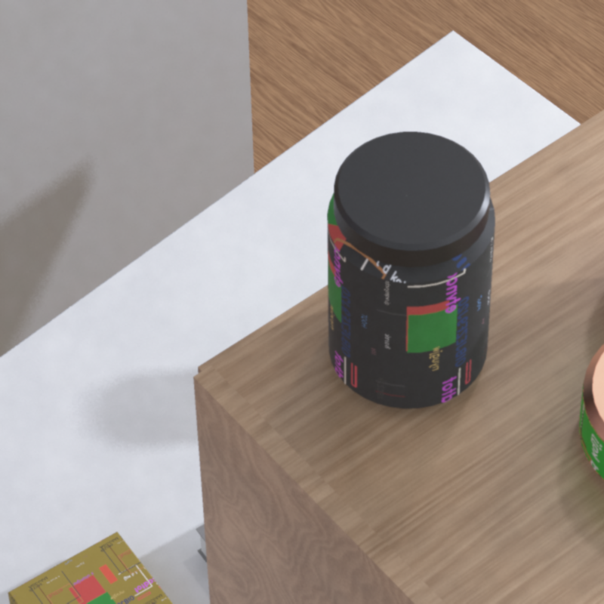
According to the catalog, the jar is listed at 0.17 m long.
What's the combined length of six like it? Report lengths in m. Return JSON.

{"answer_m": 1.02}

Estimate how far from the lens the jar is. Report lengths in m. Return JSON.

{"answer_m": 1.6}

